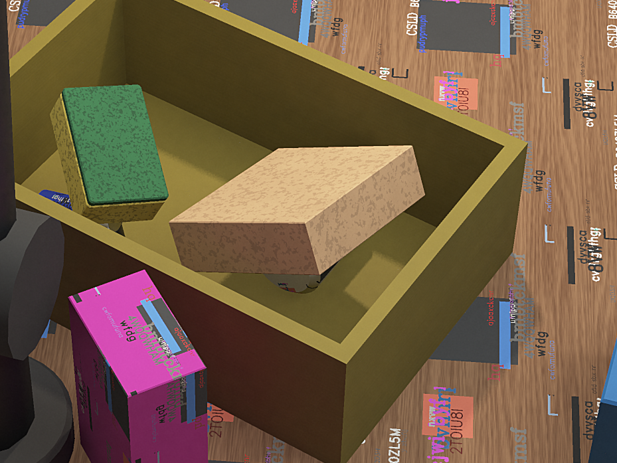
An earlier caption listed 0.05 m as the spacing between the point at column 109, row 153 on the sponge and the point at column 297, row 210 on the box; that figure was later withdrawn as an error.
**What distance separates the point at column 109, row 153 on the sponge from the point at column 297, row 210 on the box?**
0.18 m

